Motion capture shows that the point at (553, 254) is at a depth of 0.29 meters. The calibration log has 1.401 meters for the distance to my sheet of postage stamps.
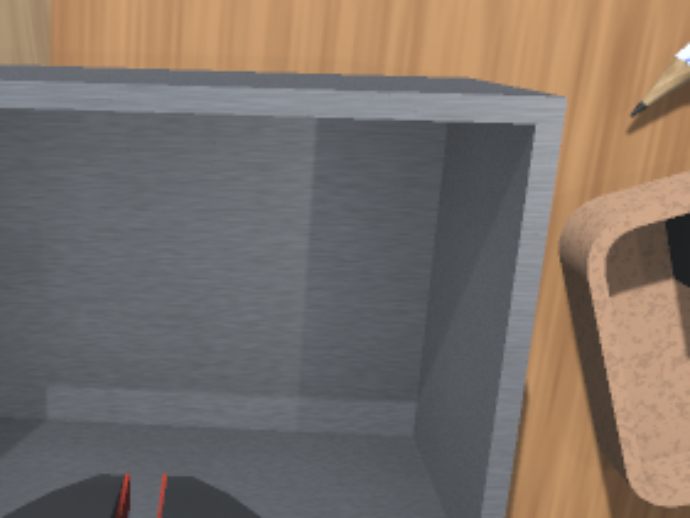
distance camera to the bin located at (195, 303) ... 0.278 meters
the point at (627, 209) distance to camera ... 0.267 meters
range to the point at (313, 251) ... 0.278 meters
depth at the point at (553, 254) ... 0.29 meters
